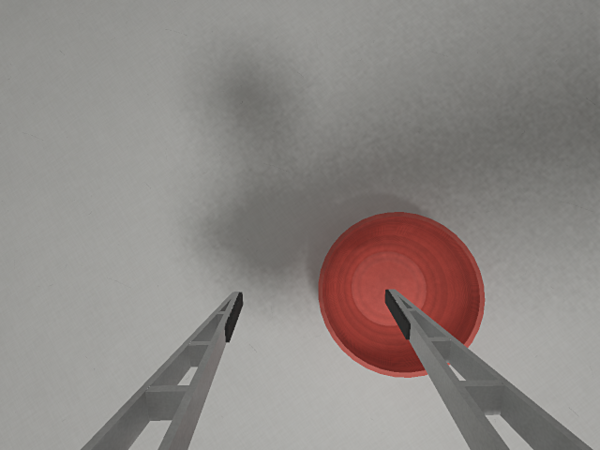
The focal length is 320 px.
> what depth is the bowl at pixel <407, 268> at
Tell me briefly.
It's roughly 0.25 m from the lens.
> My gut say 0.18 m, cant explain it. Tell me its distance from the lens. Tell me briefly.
Maybe 0.25 m.
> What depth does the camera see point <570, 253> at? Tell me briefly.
Maybe 0.24 m.
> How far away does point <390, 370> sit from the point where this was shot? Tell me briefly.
0.2 m from the camera.
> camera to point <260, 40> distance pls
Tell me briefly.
I'd say 0.29 m.
